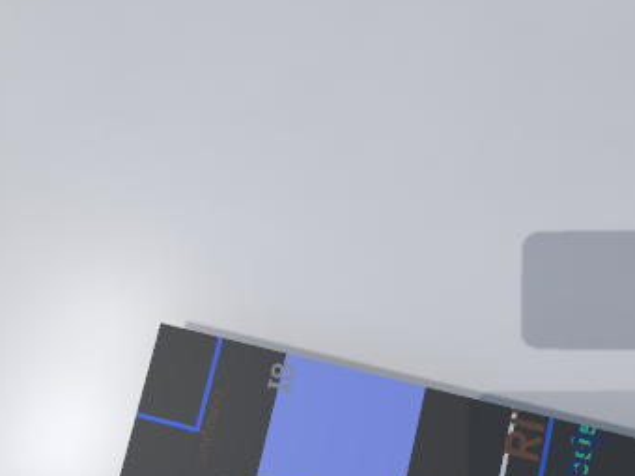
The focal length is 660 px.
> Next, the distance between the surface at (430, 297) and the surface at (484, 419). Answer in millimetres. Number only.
45
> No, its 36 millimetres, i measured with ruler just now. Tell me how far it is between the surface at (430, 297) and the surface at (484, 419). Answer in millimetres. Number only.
36
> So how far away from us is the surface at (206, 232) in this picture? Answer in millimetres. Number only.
188
